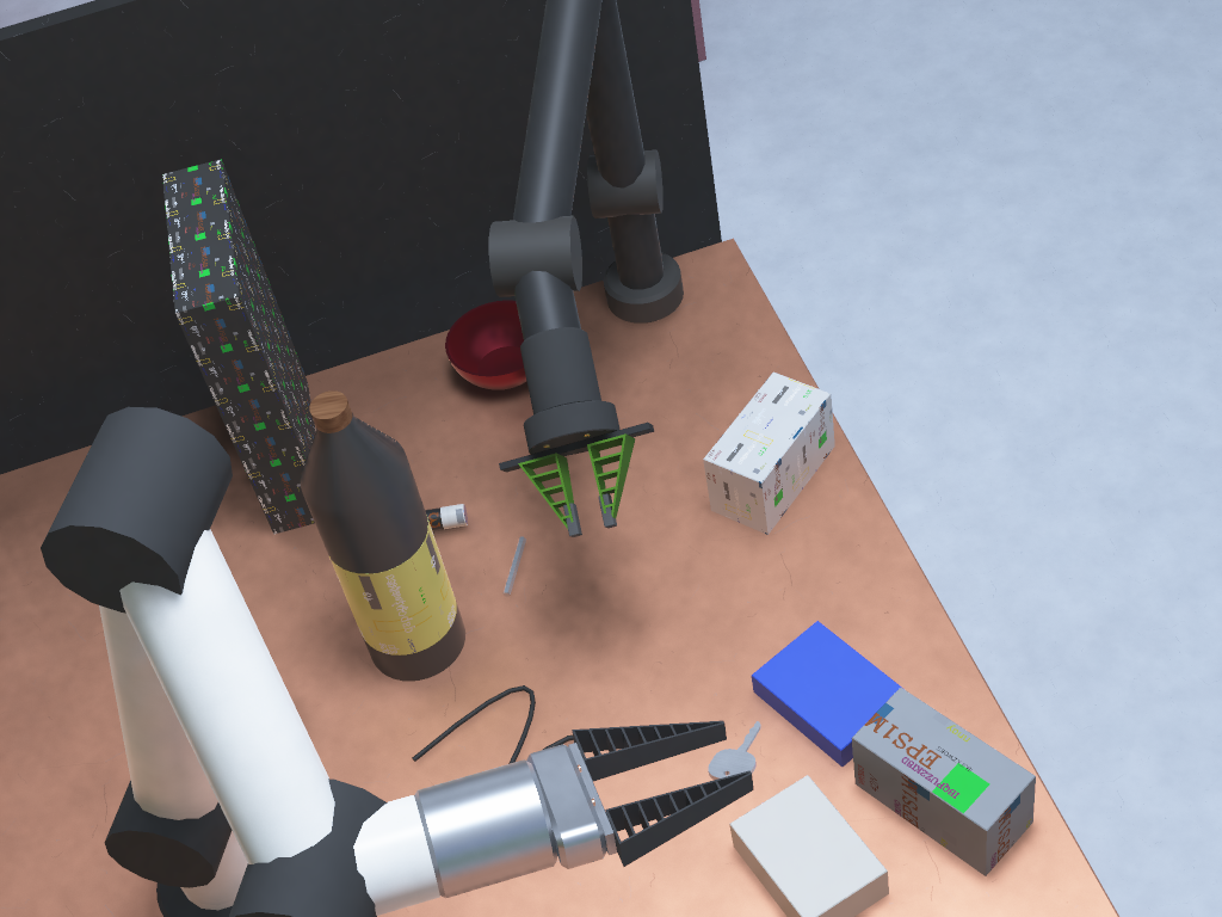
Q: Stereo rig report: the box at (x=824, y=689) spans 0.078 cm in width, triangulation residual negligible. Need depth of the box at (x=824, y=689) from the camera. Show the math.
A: 0.078 cm can't be right, so I'll go by the picture.
Physical size ~ 9.6 cm
Opposite edges: (782, 651), (866, 722)
Size in pixels = sqrt((866 - 782)**2 + (722 - 651)**2) = 110 px
Focal length ~ 1790 px
Depth = focal length * physical size / size in pixels = 1790 * 9.6 / 110 = 156.2 cm
